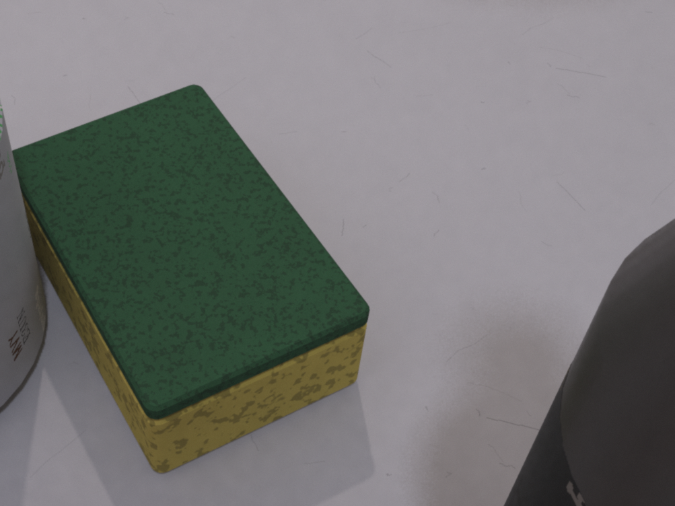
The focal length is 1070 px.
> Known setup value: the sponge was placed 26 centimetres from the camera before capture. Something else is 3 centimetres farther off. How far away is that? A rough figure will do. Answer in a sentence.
It works out to 29 centimetres.
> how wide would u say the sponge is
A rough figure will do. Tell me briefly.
6 centimetres
